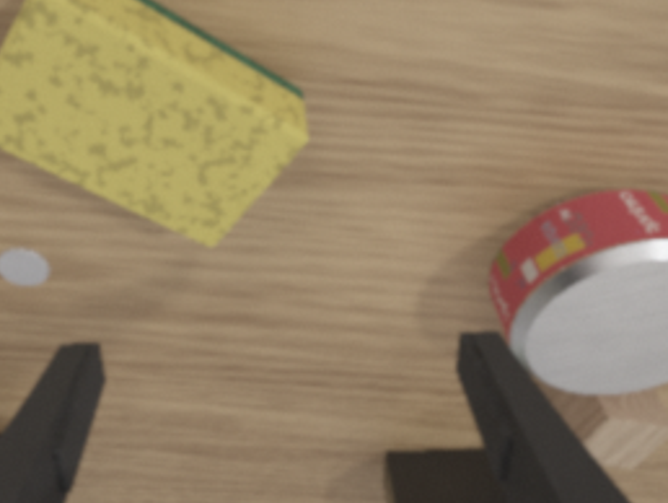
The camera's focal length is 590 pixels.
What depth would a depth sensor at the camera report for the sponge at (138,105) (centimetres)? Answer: 15.9cm
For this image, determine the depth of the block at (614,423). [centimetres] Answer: 28.9cm
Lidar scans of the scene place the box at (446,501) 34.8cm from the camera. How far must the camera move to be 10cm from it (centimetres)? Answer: 24.8cm
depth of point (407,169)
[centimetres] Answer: 22.2cm
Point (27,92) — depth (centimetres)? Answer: 15.2cm
